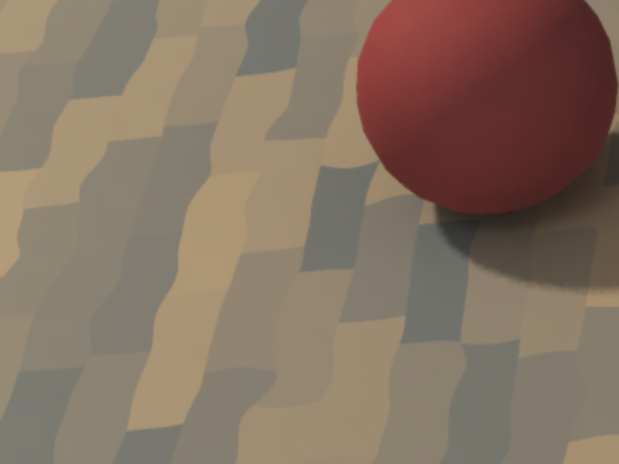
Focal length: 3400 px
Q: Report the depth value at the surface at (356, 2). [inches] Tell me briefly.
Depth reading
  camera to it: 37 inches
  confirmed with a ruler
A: You said it's 37 inches.
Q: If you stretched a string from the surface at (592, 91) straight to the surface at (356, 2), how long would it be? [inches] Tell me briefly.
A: It comes to 6 inches.
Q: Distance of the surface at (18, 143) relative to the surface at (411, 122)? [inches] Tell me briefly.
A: It comes to 6 inches.
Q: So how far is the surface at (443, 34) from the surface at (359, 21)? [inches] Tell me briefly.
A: Straight line: 5 inches.
